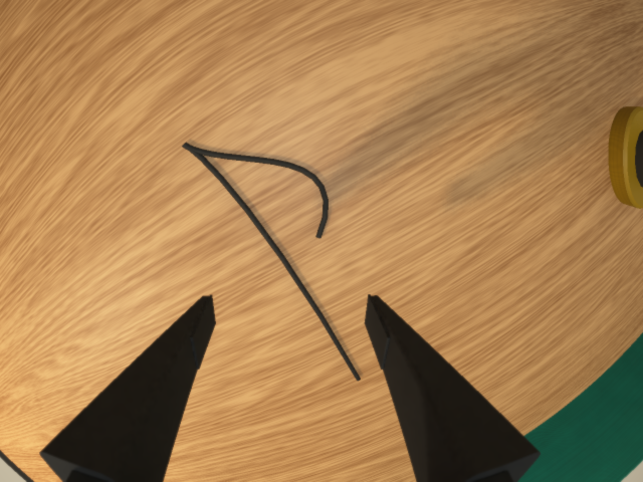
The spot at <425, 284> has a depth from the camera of 19.6 cm.
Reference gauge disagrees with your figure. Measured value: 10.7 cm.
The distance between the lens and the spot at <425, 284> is 10.7 cm.
